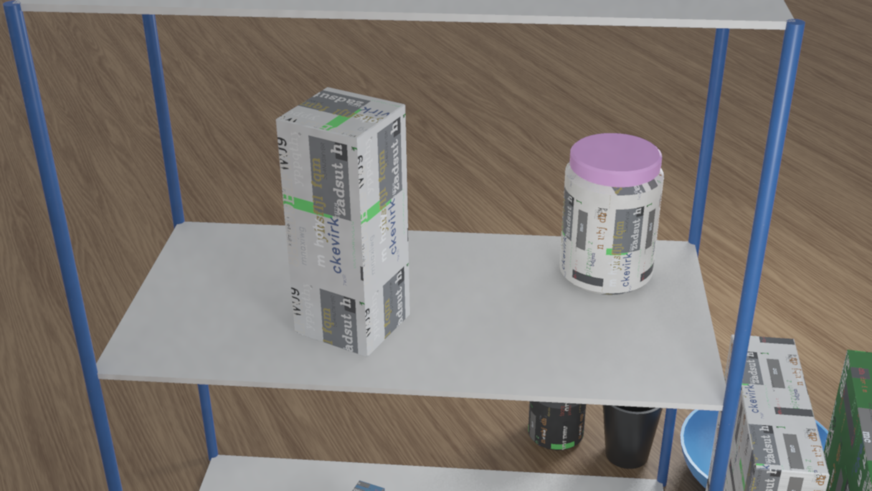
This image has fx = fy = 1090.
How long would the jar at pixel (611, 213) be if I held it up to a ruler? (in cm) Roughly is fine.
roughly 14 cm
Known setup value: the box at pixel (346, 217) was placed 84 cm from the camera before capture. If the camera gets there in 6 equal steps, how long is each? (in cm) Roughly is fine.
14 cm
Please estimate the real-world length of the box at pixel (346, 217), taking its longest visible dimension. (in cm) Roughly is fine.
roughly 21 cm
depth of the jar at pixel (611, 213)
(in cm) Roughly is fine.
roughly 93 cm
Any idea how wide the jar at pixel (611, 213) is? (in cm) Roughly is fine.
roughly 8 cm
